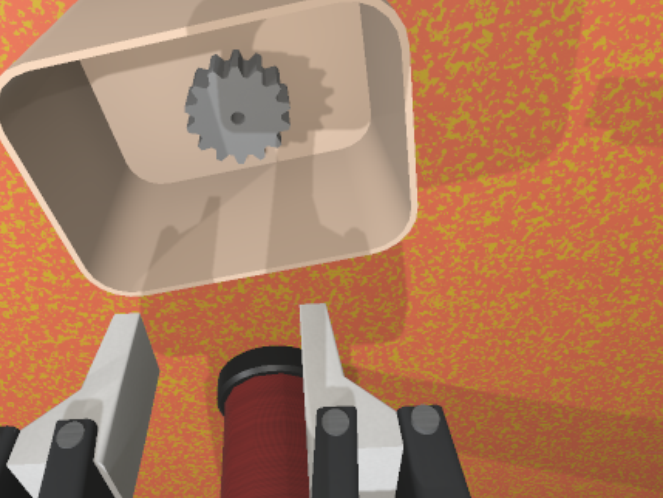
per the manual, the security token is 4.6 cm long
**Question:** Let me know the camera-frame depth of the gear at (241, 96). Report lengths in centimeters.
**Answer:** 22.6 cm

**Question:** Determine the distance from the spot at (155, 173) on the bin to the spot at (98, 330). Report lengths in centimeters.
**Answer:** 14.4 cm

